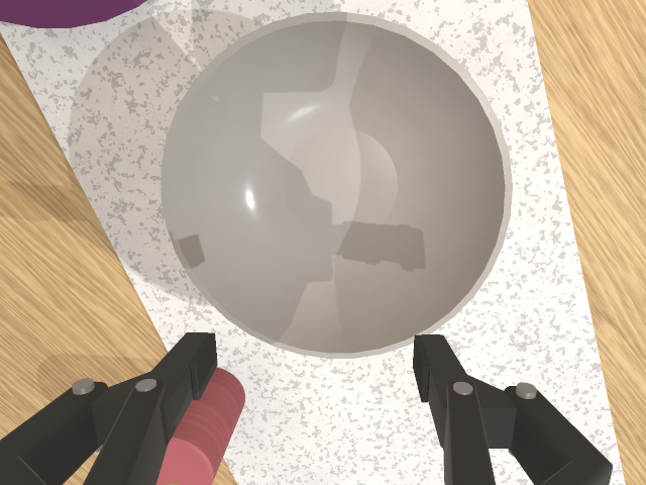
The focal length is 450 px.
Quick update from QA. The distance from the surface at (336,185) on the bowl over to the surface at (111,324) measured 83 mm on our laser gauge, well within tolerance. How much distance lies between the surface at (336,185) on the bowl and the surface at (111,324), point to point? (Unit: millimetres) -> 83 mm
